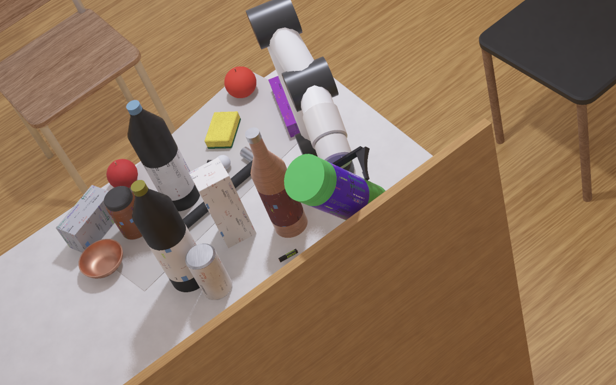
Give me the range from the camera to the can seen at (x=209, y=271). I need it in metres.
2.05 m
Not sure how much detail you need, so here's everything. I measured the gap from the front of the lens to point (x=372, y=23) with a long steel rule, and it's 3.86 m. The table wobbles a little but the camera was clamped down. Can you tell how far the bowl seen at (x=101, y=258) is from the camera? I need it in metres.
2.28 m
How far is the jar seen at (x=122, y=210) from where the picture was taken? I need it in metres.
2.22 m
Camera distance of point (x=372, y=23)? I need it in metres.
3.86 m
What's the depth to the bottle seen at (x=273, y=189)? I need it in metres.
2.06 m
